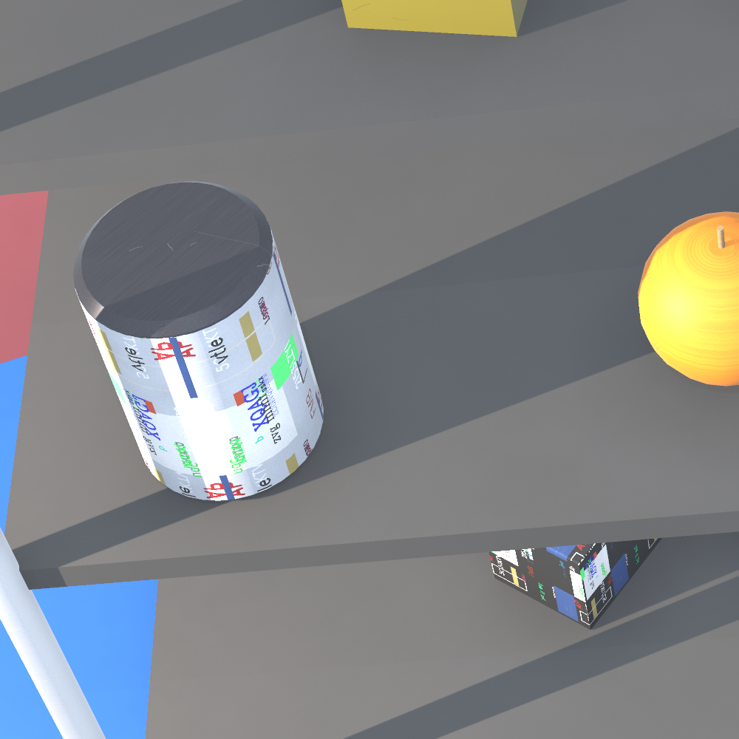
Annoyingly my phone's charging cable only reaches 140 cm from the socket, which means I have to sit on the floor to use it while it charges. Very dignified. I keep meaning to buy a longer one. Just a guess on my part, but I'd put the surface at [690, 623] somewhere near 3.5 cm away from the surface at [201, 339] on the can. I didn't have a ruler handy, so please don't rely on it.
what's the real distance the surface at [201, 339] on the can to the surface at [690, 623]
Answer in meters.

approx 0.365 m

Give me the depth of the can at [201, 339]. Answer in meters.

0.871 m or so.

